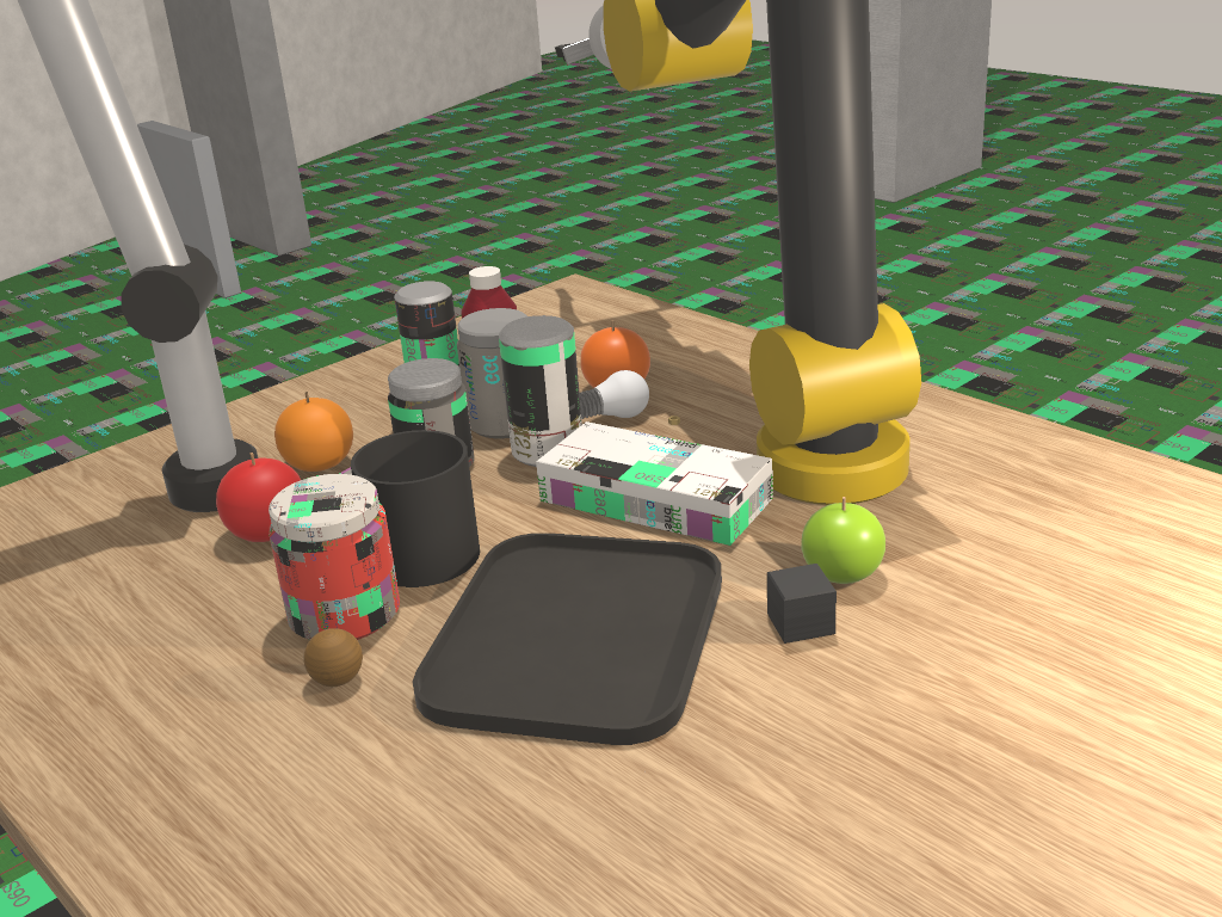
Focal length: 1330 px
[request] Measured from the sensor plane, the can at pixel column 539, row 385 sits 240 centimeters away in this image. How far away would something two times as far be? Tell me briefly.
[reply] That would be 480 centimeters.
